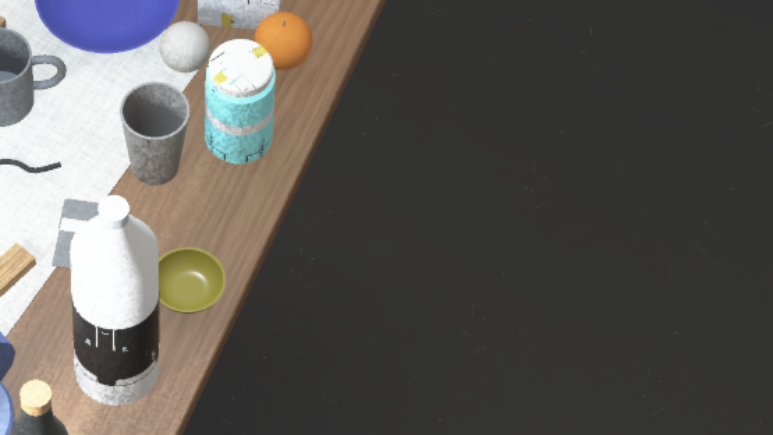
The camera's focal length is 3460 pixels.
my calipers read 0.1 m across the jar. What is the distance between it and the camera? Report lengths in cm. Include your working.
Real span: about 10.0 cm (given)
Edges: (205, 100), (273, 103)
Apparent span = sqrt((273 - 205)^2 + (103 - 100)^2) = 68 px
Distance = focal length * real span / apparent span = 3460 * 10.0 / 68 = 508.8 cm
